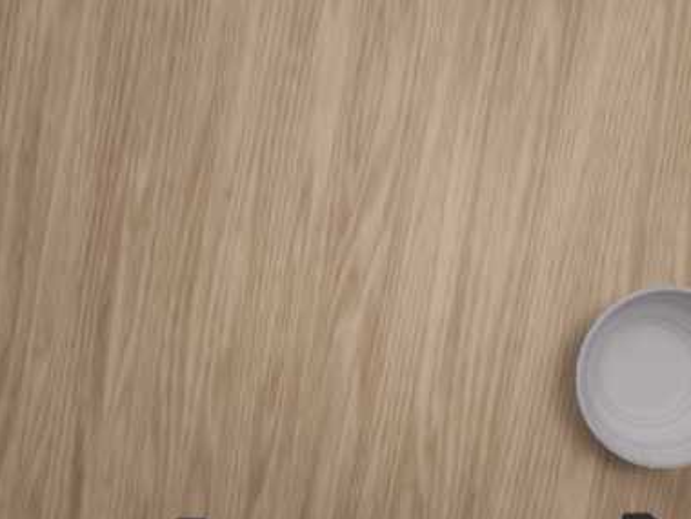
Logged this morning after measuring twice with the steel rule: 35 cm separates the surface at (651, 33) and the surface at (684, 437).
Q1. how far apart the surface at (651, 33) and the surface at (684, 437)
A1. 35 cm

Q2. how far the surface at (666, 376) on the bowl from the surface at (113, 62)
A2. 54.9 cm

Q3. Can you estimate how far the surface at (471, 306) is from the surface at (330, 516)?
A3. 22.5 cm

